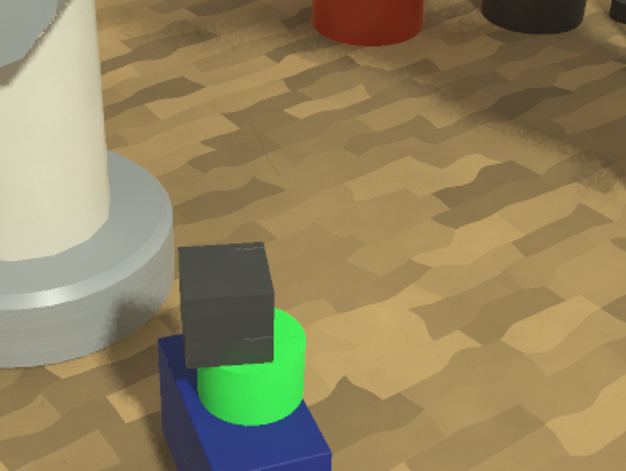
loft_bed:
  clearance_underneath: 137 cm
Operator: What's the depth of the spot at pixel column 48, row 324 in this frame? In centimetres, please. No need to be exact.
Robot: 42 cm
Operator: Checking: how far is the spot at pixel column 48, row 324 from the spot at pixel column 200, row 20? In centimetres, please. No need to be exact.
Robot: 32 cm
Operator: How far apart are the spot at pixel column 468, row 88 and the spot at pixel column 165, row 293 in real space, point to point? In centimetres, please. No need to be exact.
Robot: 24 cm
